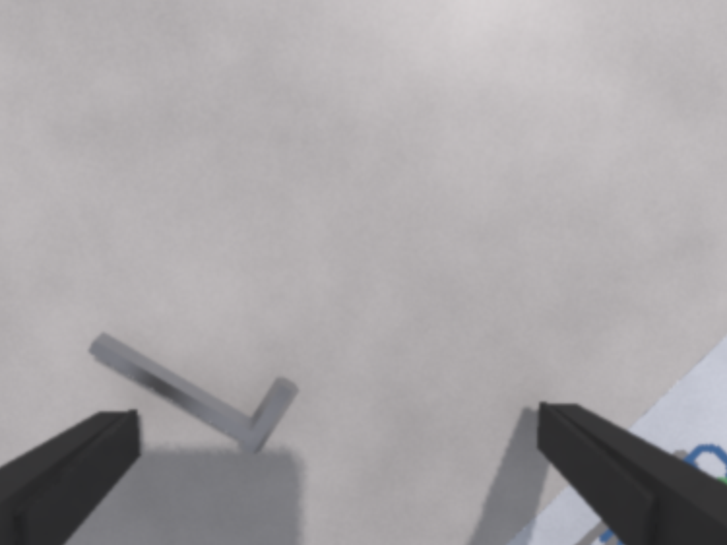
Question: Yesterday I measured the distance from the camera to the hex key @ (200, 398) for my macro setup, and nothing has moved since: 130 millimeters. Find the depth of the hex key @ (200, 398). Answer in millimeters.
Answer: Depth: 130 millimeters.

